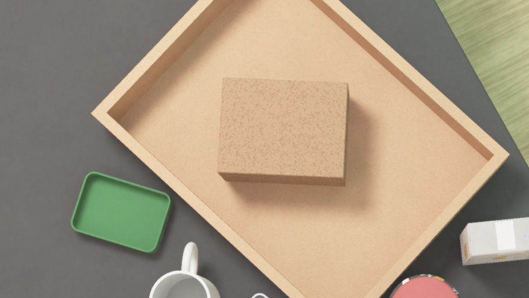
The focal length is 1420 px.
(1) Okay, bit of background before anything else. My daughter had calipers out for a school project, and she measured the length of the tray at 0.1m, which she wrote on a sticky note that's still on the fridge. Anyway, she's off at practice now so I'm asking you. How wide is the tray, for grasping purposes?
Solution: 0.07m
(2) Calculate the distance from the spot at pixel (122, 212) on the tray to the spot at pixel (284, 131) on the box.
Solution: 0.21m
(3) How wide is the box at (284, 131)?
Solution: 0.13m
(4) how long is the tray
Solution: 0.1m
